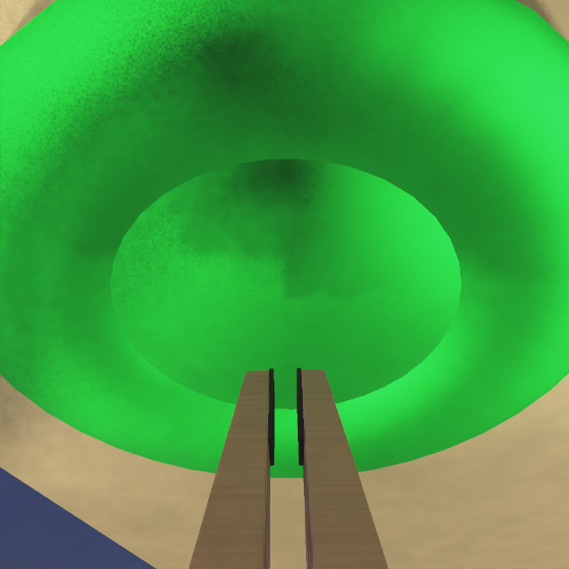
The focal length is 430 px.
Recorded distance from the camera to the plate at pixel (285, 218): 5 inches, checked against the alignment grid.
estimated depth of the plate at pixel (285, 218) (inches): 5
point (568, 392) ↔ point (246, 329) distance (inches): 6
